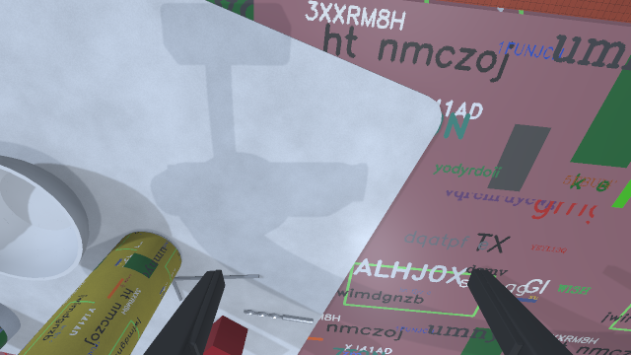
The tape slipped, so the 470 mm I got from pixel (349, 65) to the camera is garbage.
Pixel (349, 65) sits 184 mm from the camera.
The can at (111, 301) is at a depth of 190 mm.
